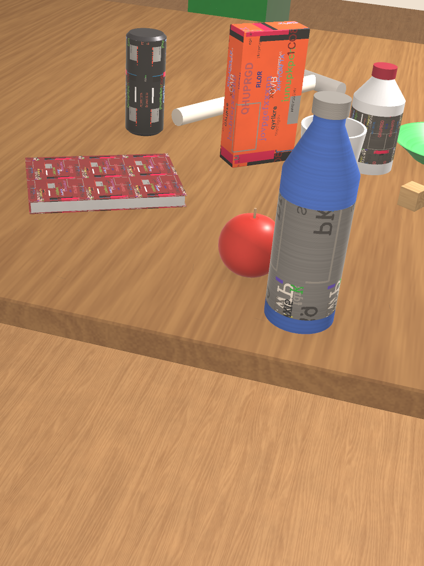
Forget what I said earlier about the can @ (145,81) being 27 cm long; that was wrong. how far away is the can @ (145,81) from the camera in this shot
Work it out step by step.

Real span ≈ 13.9 cm
Edges: (145, 135), (146, 28)
Apparent span = √((146 − 145)² + (135 − 28)²) = 107 px
Focal length ≈ 760 px
Distance from the camera = focal length × real span ÷ apparent span = 760 × 13.9 ÷ 107 = 98.7 cm
